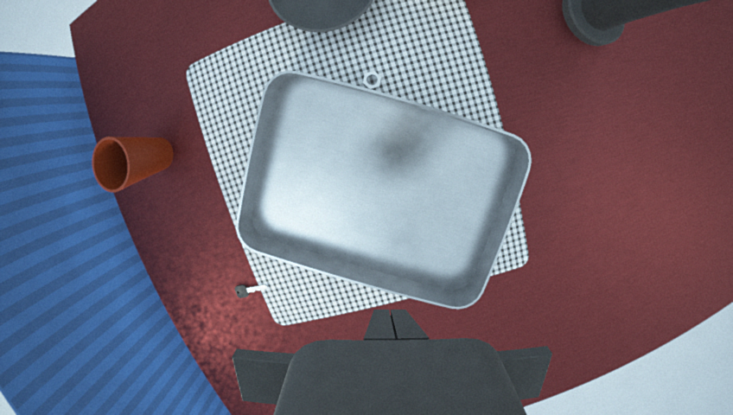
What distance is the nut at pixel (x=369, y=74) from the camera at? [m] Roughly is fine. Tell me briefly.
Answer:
Looks like 0.4 m.
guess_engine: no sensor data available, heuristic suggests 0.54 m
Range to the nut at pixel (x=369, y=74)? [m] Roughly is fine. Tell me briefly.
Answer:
Somewhere near 0.4 m.
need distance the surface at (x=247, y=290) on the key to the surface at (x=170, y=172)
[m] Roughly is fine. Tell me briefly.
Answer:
About 0.2 m.
